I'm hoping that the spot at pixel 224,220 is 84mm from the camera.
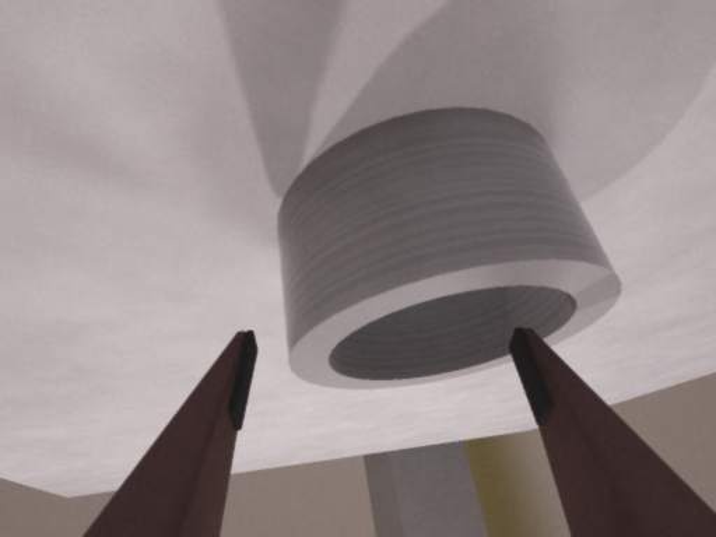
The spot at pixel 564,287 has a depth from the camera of 106mm.
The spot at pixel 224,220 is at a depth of 137mm.
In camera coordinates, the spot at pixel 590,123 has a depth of 126mm.
